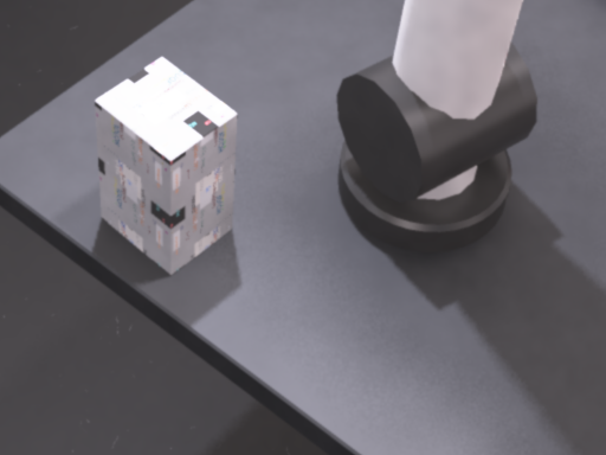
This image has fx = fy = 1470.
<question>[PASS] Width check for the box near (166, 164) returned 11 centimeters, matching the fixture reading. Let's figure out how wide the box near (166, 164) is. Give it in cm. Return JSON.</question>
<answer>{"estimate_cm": 11}</answer>
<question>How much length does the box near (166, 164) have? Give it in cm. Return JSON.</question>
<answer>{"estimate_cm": 17.5}</answer>
